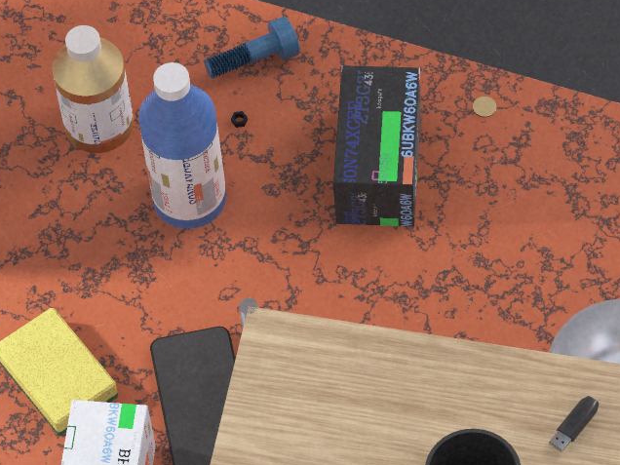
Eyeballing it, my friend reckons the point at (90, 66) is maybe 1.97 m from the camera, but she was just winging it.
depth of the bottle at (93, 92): 2.61 m
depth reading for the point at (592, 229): 2.62 m
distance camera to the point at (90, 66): 2.6 m
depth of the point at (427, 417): 2.23 m
